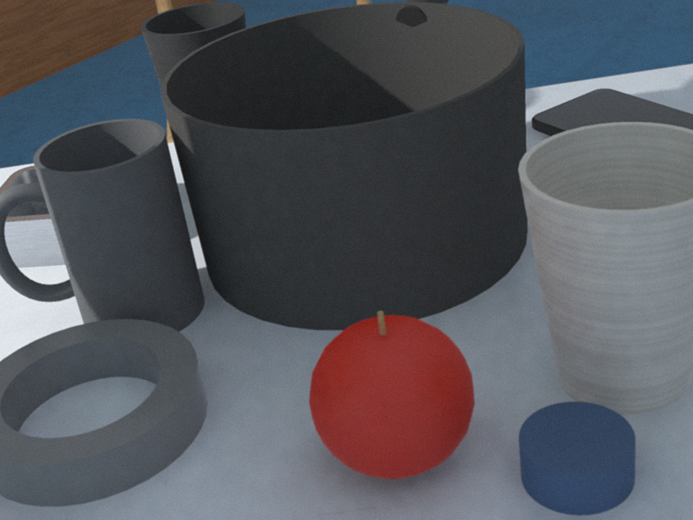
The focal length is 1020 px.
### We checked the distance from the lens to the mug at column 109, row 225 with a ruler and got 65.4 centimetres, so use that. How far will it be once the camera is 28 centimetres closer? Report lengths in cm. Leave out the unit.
37.4

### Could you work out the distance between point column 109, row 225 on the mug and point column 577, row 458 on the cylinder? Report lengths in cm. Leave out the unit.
32.8

